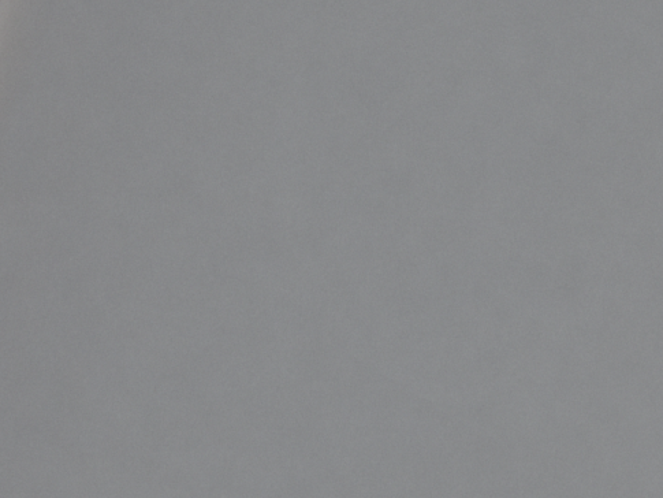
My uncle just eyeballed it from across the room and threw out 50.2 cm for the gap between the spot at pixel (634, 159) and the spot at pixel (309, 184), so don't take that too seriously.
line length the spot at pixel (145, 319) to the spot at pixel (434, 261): 1.9 cm
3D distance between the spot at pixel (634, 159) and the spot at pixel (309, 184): 1.8 cm
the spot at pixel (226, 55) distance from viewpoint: 17.8 cm
